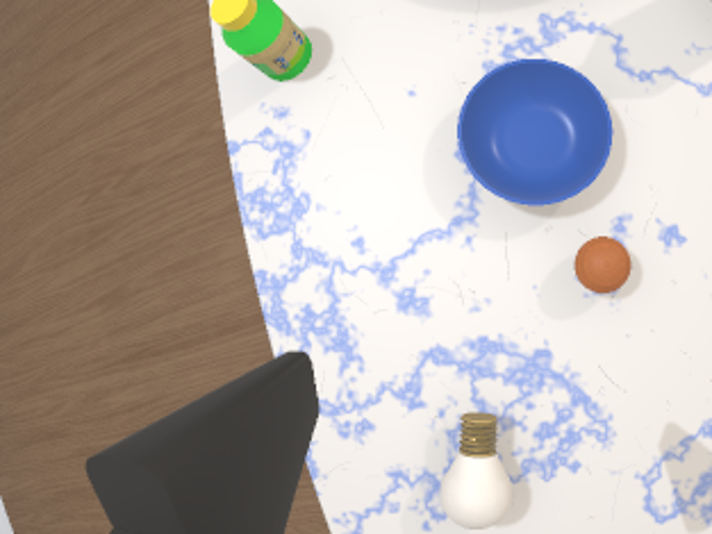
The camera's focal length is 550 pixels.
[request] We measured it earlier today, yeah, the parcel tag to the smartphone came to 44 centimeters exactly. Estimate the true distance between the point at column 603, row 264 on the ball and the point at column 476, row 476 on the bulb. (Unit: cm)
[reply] Approx. 16.2 centimeters.
